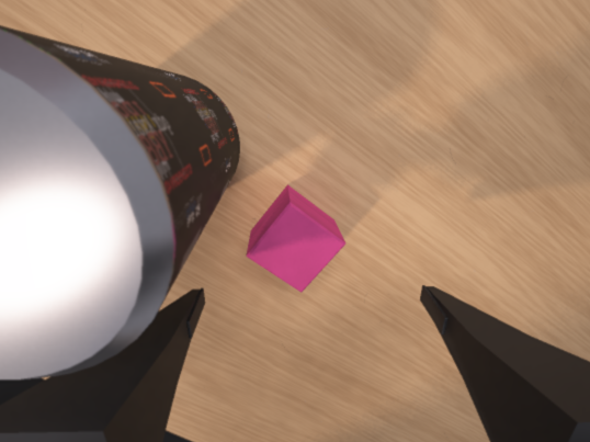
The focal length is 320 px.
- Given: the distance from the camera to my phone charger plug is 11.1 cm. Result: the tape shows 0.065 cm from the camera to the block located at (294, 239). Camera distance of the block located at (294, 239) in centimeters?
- About 14.9 cm, going by the photo. Is 0.065 cm a typo?
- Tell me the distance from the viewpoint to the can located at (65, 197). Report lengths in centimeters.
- 4.8 cm, roughly.
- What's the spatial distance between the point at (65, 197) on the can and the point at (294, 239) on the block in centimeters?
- Close to 10.8 cm.
